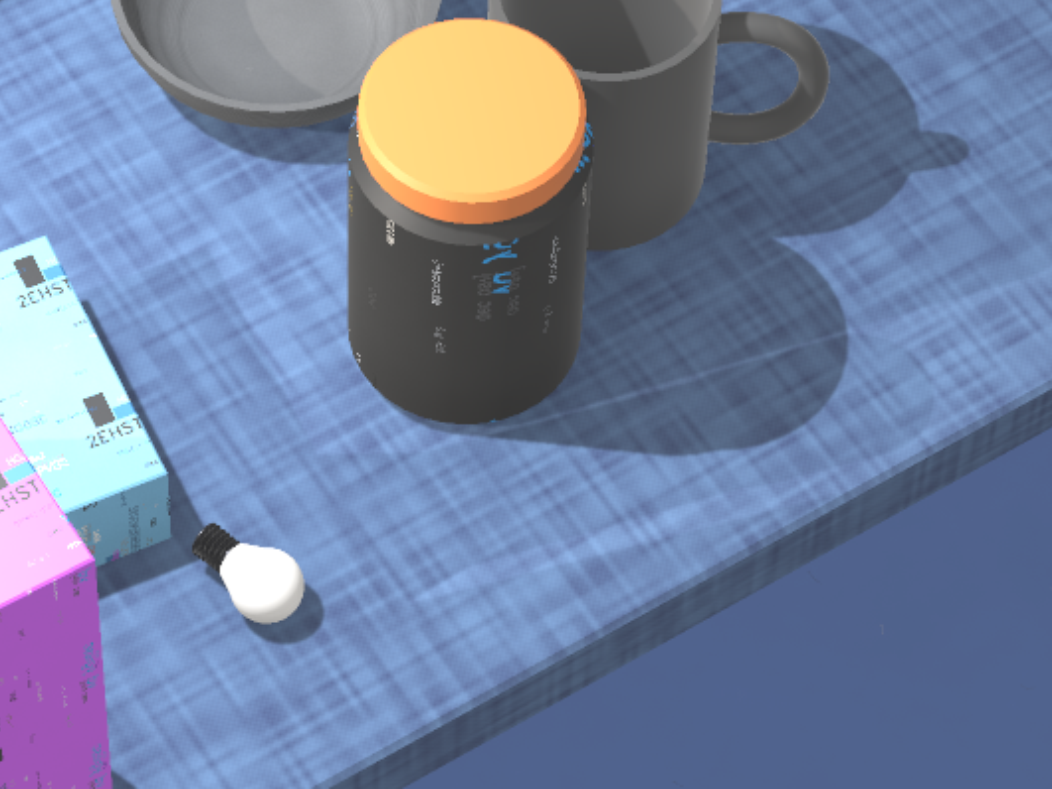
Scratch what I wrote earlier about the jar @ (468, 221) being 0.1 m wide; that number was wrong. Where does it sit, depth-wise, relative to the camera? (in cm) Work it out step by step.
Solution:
Real span ≈ 7.2 cm
Edges: (348, 219), (586, 222)
Span in the image = √((586 − 348)² + (222 − 219)²) = 238 px
Focal length ≈ 4960 px
Depth = focal length × real span / span in the image = 4960 × 7.2 / 238 = 150.1 cm
